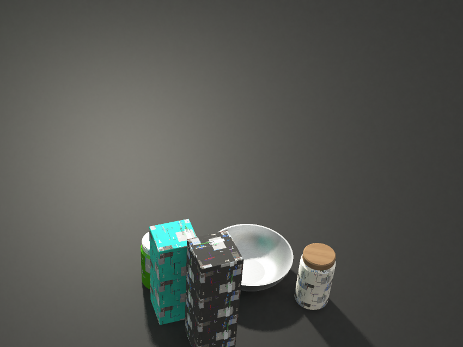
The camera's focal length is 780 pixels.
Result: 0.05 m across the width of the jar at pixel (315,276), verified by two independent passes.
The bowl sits 1.27 m from the camera.
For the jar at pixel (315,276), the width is 0.05 m.
